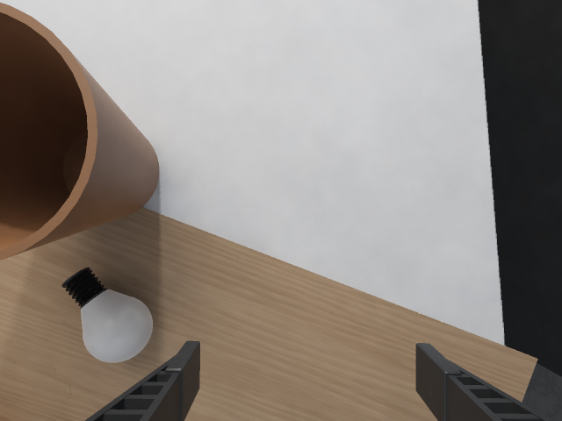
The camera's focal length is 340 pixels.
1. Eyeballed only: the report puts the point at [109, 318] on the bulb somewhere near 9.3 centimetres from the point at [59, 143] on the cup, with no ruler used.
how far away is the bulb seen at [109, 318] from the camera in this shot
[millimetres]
Approximately 181 mm.
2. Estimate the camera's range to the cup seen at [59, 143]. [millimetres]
Approximately 199 mm.
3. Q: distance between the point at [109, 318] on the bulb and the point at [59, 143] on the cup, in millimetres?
Approximately 105 mm.
